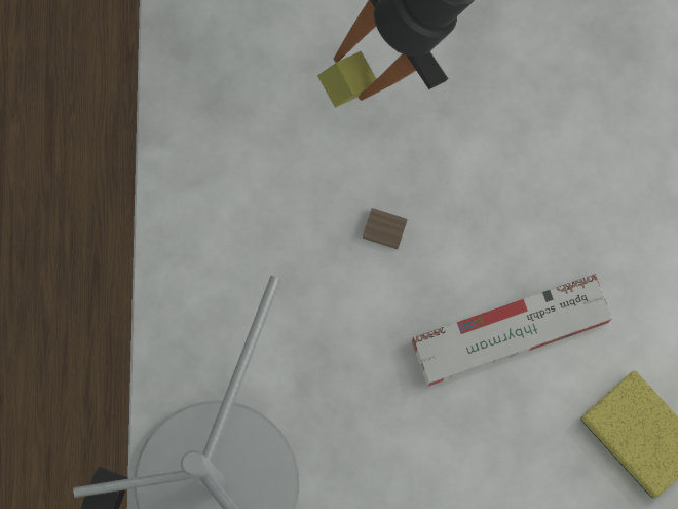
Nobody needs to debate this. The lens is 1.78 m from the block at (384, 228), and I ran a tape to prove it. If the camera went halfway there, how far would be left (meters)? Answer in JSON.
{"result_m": 0.89}
